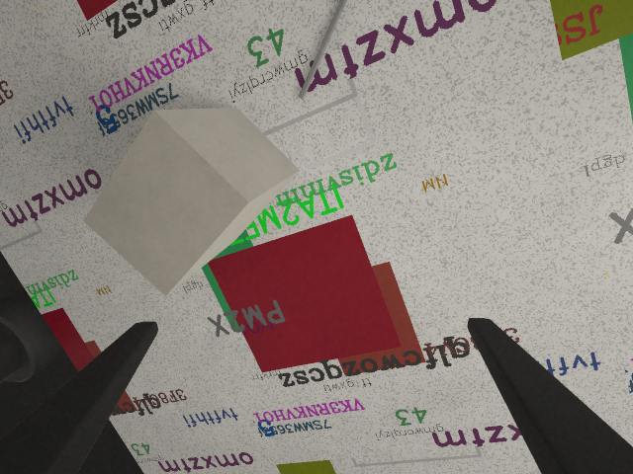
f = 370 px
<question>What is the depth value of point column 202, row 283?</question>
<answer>322mm.</answer>
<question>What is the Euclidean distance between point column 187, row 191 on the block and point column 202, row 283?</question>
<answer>154mm.</answer>
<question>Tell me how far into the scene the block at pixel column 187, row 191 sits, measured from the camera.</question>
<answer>187mm.</answer>
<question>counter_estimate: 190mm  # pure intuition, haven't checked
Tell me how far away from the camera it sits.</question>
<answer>187mm.</answer>
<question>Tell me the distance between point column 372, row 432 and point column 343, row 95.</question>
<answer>289mm.</answer>
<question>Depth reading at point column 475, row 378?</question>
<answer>292mm.</answer>
